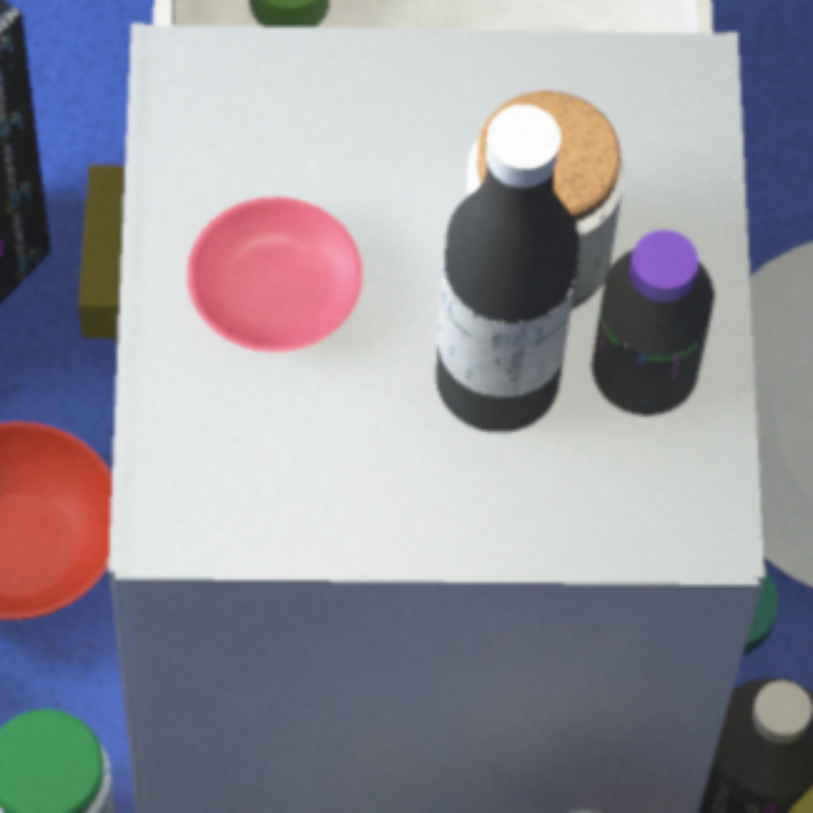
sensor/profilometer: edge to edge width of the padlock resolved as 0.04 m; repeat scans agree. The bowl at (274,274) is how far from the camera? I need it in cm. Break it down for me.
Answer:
Physical size ~ 8.1 cm
Edges: (216, 331), (331, 216)
Apparent size = sqrt((331 - 216)**2 + (331 - 216)**2) = 163 px
Focal length ~ 3740 px
Distance = focal length * physical size / apparent size = 3740 * 8.1 / 163 = 185.9 cm
